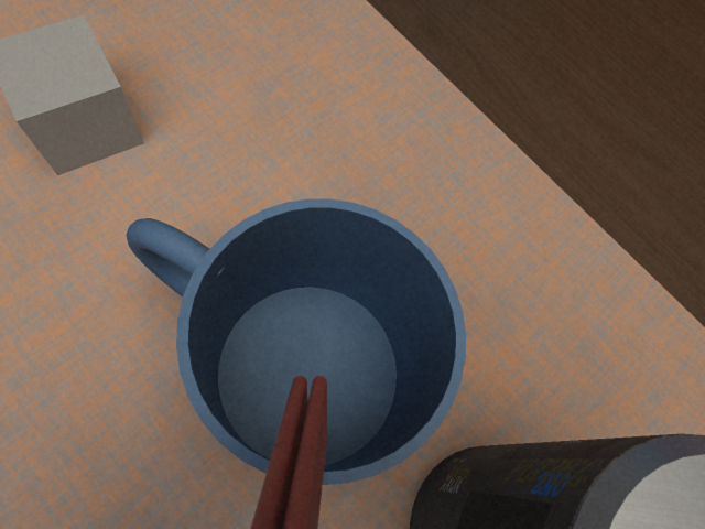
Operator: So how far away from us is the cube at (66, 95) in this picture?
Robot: about 20.2 cm
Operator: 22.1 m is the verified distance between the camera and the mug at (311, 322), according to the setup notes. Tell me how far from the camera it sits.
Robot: 22.1 m can't be right. It looks like about 22.1 cm.
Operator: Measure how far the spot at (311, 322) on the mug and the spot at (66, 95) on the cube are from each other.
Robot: about 13.3 cm
